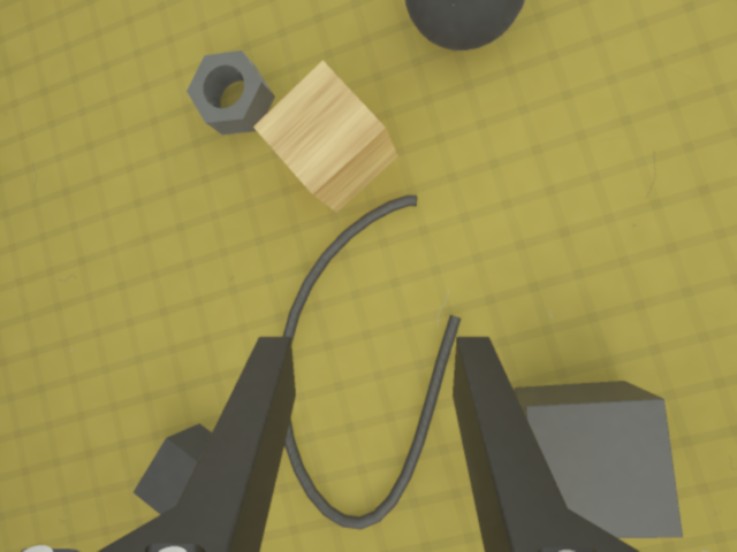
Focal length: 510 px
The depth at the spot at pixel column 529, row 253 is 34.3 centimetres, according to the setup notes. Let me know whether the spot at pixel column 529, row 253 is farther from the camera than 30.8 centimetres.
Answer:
Yes.
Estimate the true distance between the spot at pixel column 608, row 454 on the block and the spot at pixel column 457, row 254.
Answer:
Roughly 15.1 centimetres.
